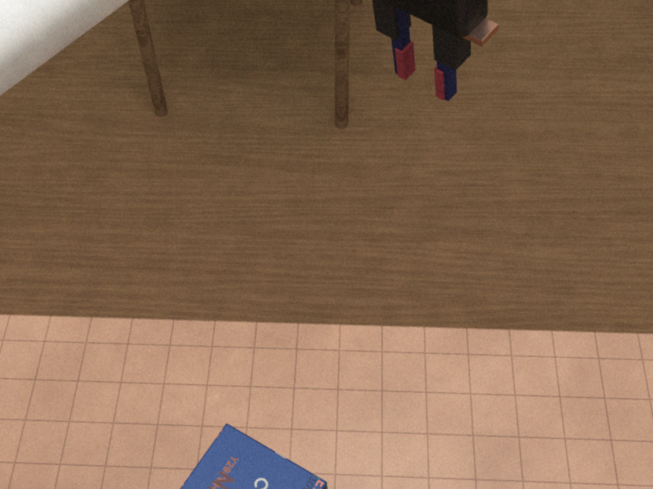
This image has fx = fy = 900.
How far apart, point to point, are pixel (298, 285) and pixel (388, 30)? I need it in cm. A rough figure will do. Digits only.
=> 99
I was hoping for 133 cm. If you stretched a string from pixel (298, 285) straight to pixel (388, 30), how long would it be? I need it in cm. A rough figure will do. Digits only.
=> 99
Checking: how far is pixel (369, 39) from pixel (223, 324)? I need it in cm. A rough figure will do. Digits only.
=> 143
